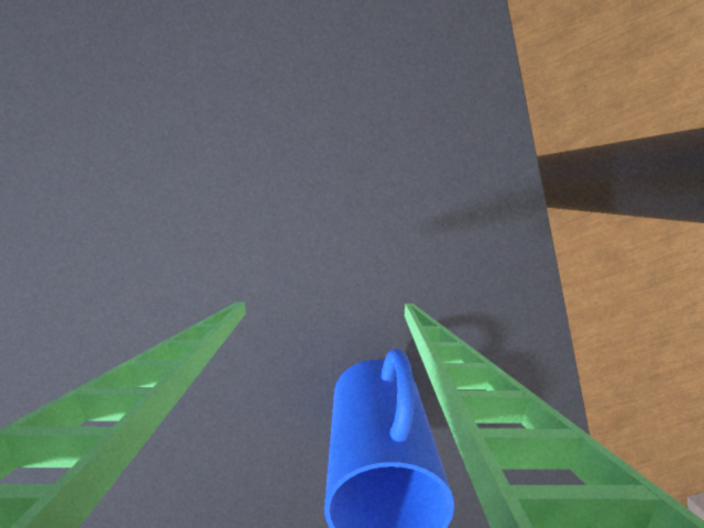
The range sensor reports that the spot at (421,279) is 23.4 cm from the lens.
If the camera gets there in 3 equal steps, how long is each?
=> 7.8 cm
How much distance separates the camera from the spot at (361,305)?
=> about 24.1 cm
